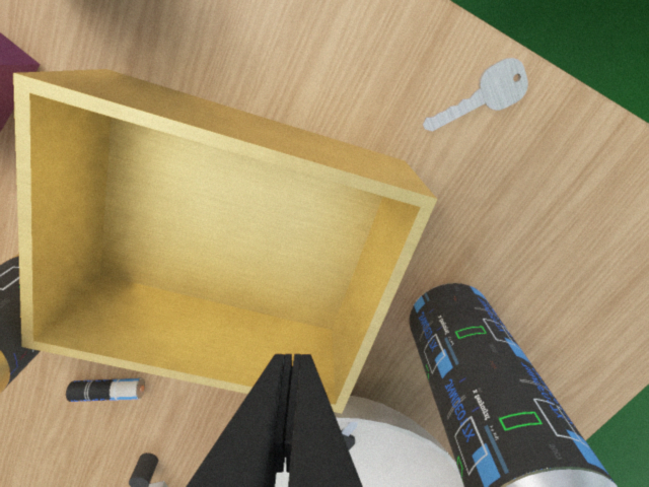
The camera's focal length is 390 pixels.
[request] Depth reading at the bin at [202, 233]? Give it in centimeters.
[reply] 23 cm
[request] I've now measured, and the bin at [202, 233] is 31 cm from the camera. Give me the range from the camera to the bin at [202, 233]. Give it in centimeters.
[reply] 31 cm
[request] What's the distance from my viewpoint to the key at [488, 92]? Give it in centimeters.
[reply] 27 cm
